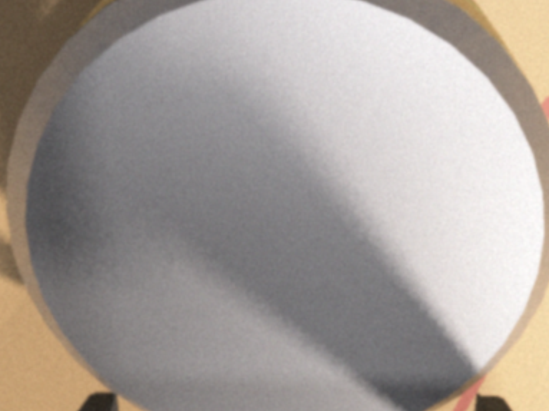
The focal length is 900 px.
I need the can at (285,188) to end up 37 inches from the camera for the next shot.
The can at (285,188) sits 5.1 inches from the camera.
